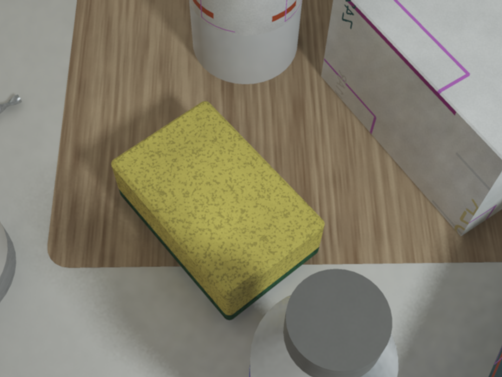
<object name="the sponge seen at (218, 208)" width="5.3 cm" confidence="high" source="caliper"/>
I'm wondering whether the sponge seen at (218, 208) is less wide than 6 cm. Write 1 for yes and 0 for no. 1
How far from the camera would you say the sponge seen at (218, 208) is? 27.7 cm.
